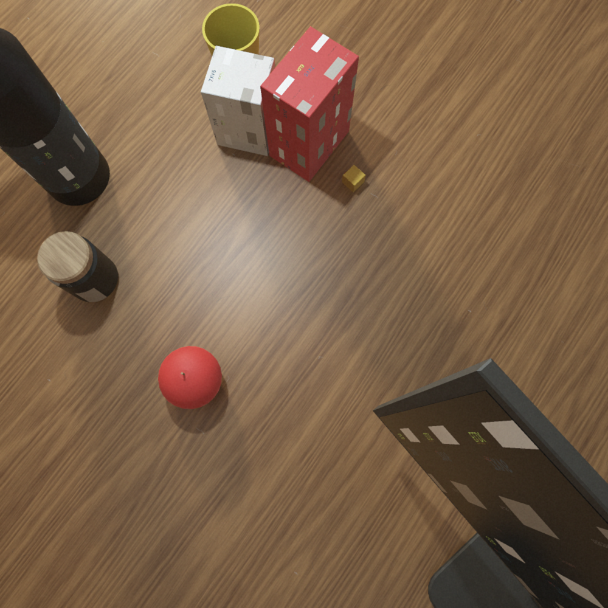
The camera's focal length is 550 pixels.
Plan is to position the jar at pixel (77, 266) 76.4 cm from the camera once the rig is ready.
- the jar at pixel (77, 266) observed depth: 62.1 cm
